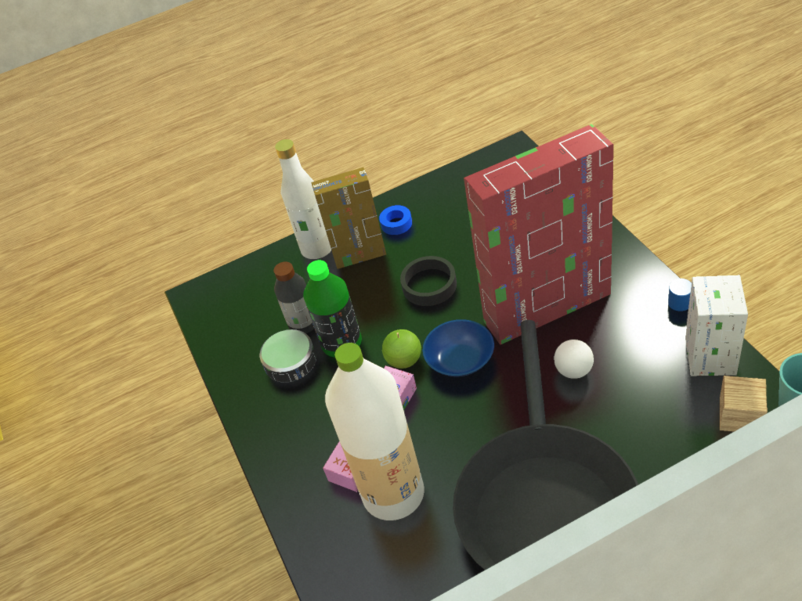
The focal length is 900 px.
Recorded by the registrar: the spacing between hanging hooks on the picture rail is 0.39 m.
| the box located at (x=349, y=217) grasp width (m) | 0.09 |
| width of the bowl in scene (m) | 0.11 |
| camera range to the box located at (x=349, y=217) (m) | 1.49 |
